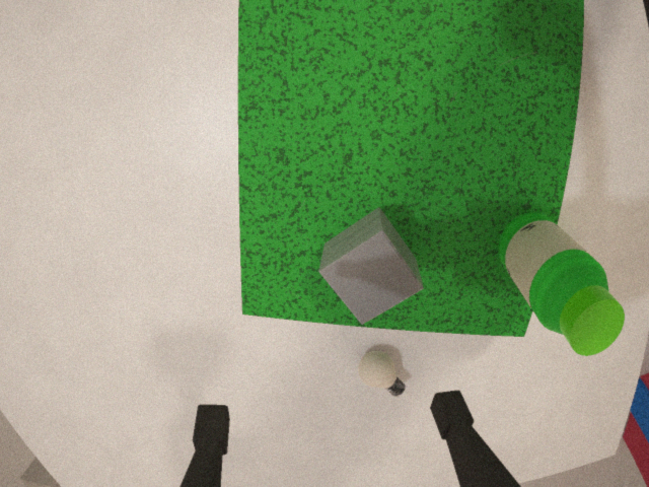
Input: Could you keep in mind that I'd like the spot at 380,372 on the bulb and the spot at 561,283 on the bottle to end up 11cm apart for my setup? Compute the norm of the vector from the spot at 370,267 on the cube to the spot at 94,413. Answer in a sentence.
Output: It comes to 32.9cm.
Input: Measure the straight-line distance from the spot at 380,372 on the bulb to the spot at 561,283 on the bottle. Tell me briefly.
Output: Around 13.4cm.
